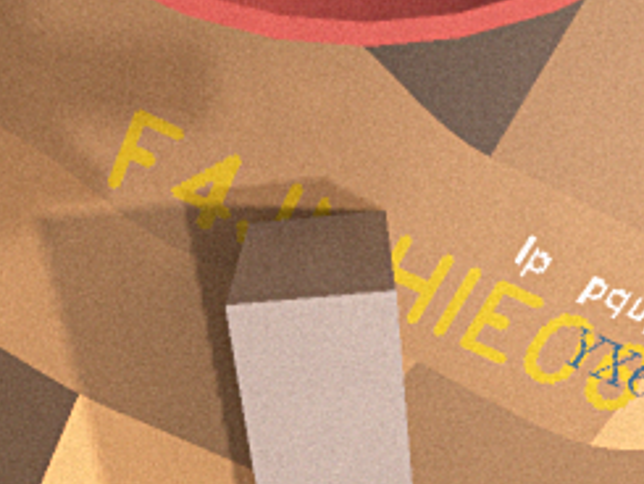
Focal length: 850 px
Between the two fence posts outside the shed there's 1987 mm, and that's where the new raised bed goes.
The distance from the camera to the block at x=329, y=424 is 139 mm.
